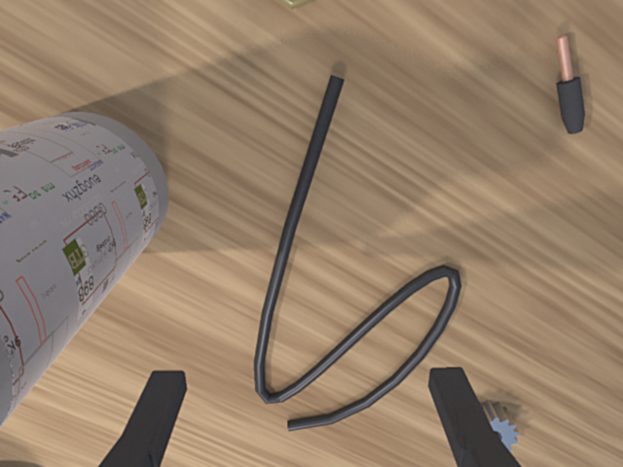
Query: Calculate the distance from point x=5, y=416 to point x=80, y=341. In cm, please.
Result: 15
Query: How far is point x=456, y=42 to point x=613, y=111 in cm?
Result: 8
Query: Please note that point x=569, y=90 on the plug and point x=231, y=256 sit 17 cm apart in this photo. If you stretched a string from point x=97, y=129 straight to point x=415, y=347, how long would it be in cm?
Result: 19
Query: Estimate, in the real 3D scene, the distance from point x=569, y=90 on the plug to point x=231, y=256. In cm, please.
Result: 17
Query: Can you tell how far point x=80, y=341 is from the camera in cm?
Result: 24
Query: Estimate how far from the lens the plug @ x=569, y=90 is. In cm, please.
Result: 18
